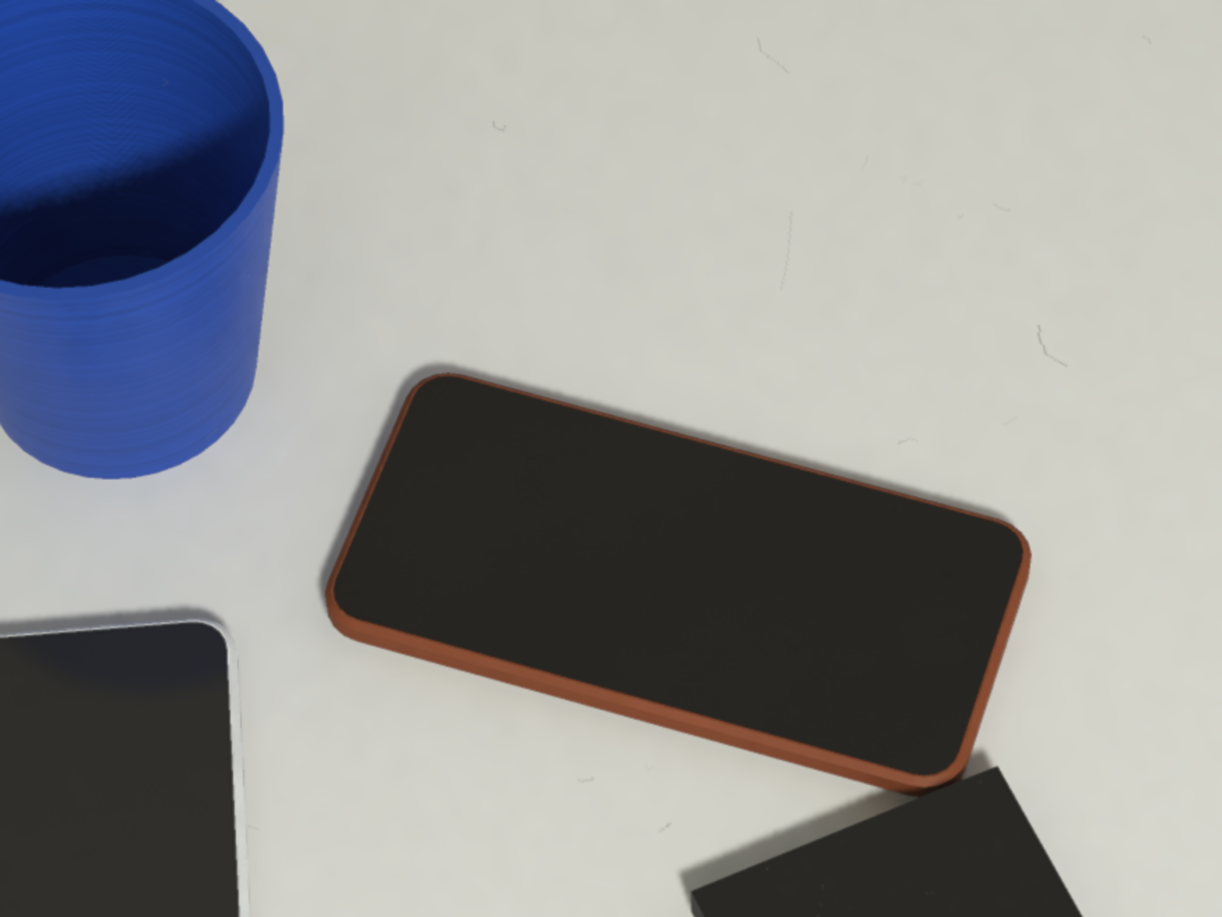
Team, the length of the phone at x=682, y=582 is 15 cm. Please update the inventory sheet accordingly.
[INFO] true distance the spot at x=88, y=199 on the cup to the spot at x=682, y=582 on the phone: 16.9 cm
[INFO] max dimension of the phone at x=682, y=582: 15 cm
